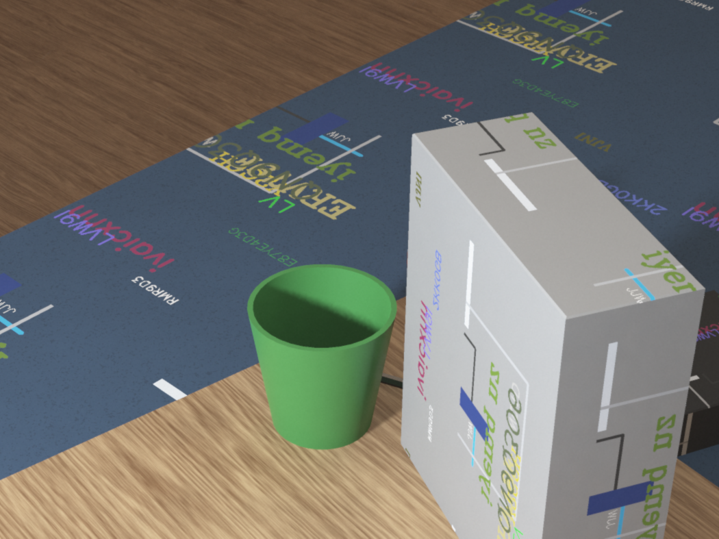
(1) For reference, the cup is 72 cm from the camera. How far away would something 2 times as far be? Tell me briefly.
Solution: It works out to 144 cm.
